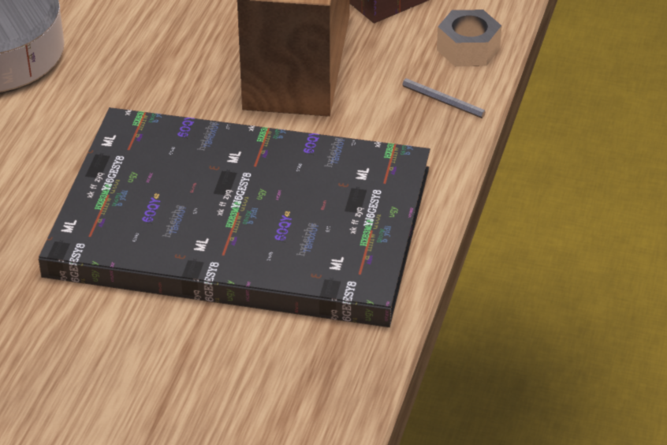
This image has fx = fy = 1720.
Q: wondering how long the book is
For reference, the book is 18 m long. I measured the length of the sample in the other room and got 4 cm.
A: 18 m can't be right. It looks like about 18 cm.
